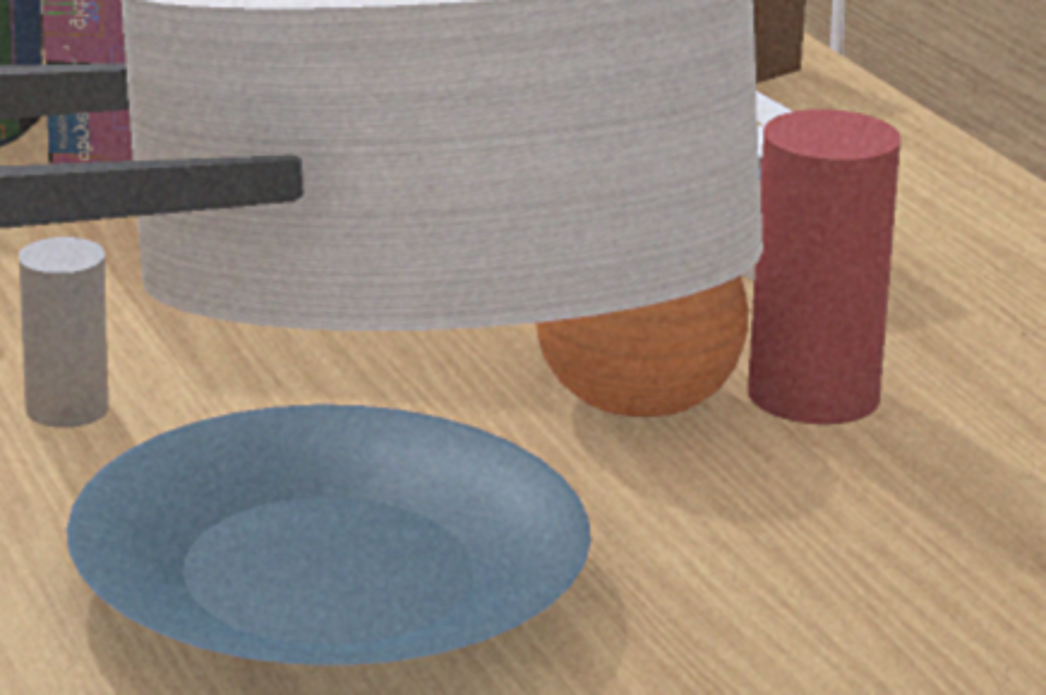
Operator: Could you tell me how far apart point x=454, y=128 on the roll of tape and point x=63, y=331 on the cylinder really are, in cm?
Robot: 45.8
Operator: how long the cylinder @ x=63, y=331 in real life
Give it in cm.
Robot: 5.6
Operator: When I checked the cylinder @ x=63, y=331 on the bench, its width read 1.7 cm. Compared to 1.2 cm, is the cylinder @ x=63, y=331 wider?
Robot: Yes.
